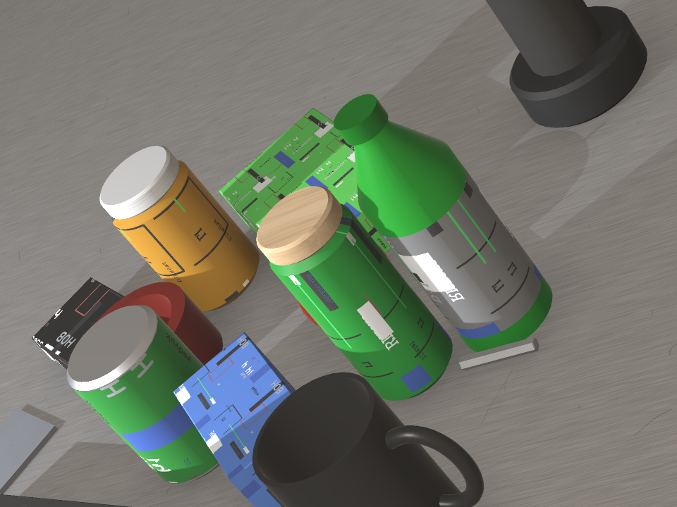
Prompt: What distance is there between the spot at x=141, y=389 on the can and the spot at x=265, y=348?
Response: about 141 millimeters

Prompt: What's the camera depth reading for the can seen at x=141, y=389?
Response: about 1136 millimeters

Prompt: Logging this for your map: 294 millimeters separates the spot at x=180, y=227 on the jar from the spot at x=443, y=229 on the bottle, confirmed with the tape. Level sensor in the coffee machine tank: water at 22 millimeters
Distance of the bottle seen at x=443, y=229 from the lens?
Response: about 1043 millimeters

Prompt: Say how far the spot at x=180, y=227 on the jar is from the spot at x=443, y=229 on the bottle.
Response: 294 millimeters

